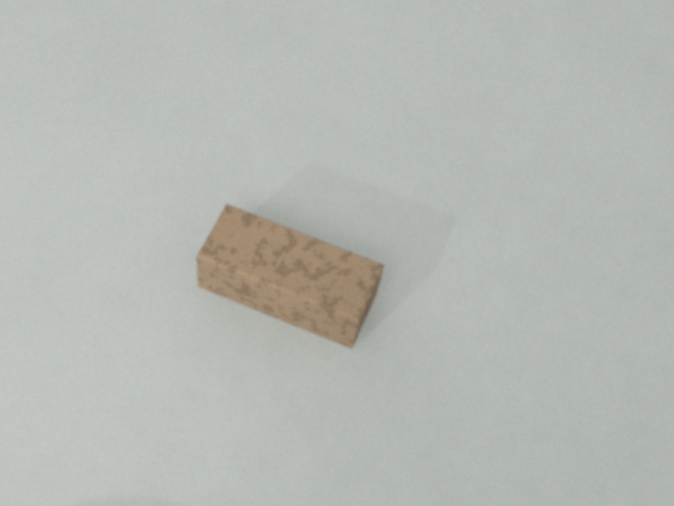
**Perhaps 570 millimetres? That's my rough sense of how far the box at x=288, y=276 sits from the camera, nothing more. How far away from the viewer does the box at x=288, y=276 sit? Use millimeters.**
Close to 362 millimetres.

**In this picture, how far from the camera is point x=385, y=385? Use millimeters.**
Approximately 369 millimetres.

